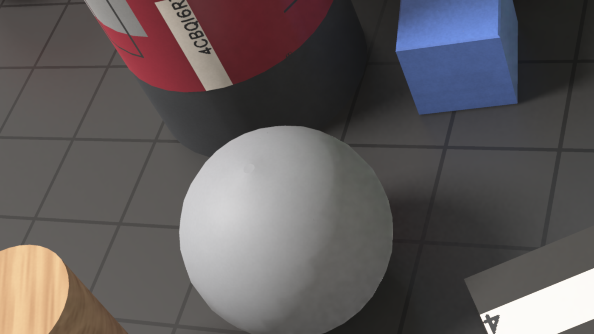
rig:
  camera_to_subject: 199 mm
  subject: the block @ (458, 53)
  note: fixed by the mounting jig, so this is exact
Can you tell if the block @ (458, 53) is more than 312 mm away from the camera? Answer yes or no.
No

